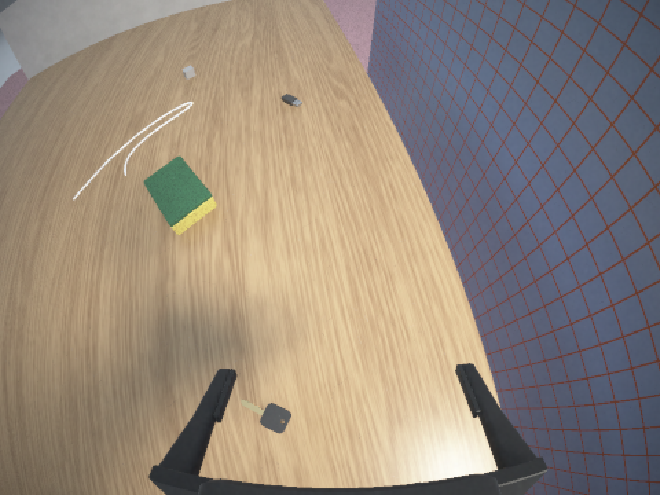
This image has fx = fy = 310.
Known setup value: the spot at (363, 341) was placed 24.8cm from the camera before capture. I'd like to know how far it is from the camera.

24.8cm

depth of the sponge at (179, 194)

28.7cm

